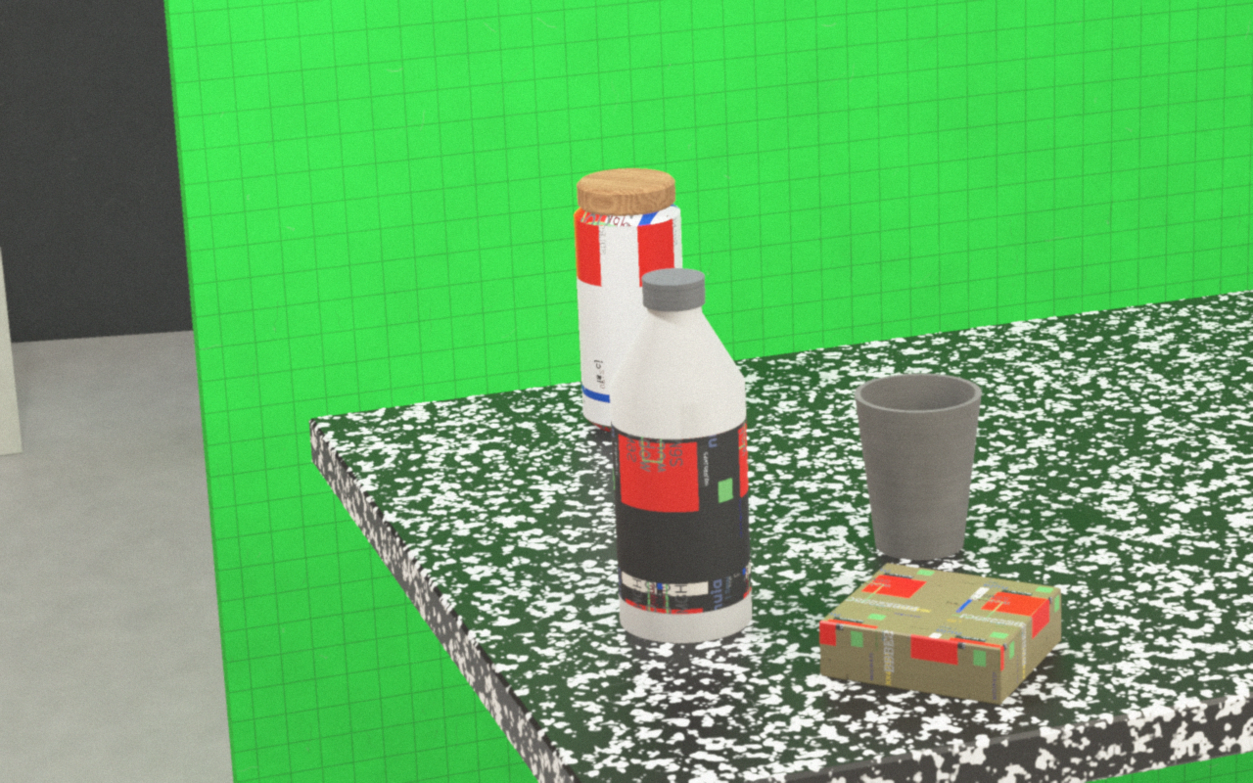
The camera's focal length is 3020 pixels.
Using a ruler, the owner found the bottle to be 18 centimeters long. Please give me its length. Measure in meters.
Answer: 0.18
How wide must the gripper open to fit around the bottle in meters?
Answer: 0.06
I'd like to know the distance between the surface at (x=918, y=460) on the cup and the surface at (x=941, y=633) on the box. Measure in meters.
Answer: 0.16
